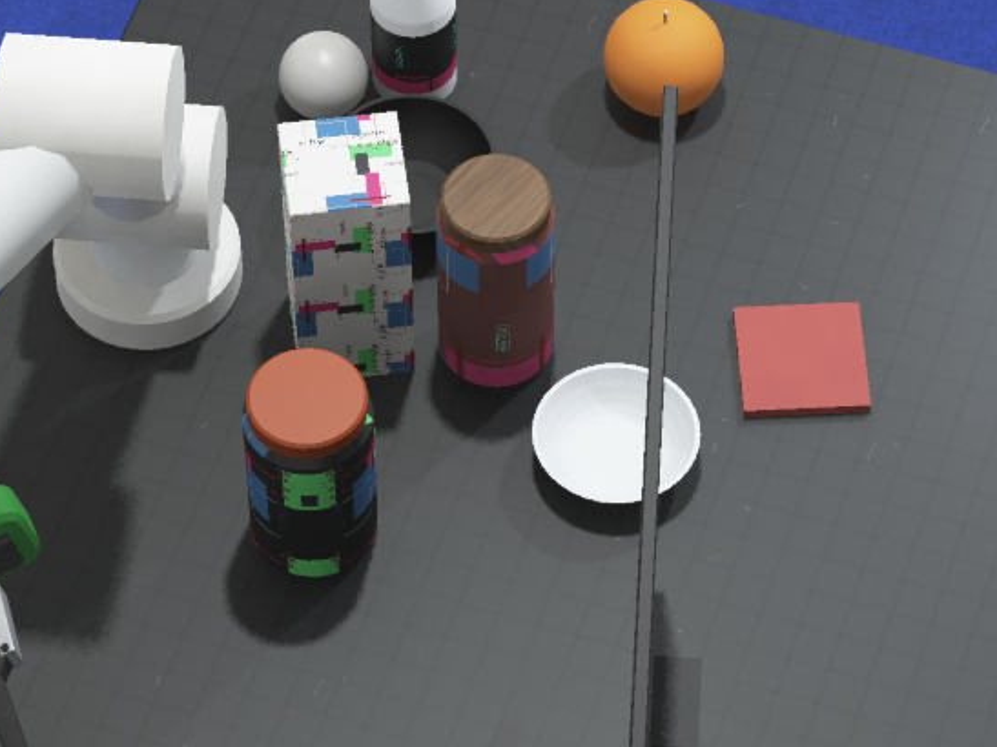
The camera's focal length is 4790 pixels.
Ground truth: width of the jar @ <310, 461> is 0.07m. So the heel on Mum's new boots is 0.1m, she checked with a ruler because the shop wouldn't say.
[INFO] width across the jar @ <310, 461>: 0.07m
